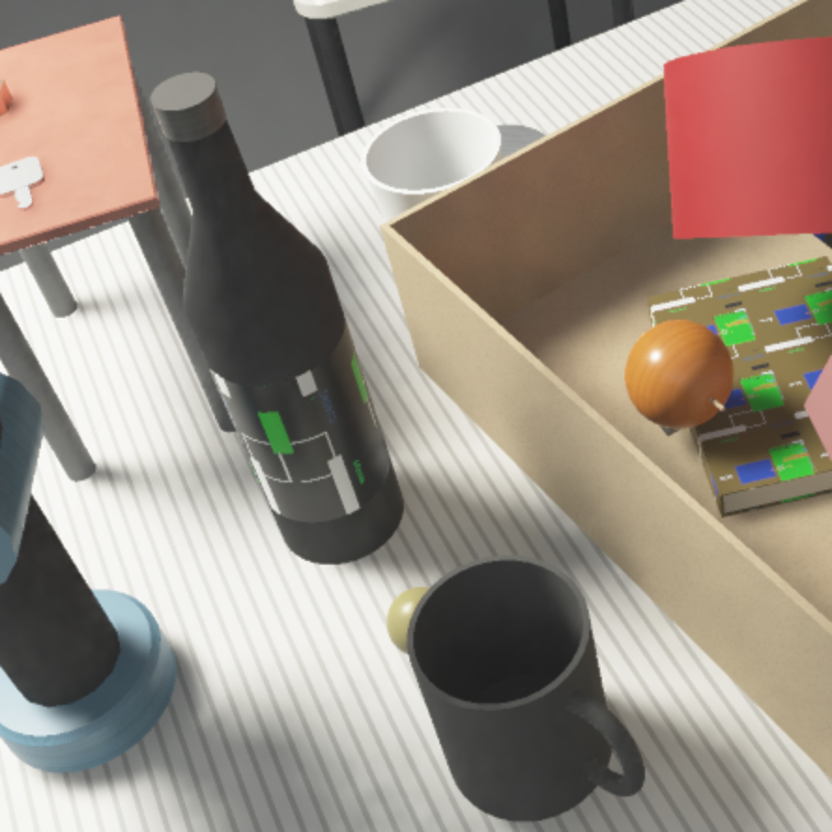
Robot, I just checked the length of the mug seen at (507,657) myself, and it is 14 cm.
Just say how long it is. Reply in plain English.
14 cm end to end.
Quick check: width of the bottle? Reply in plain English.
8 cm
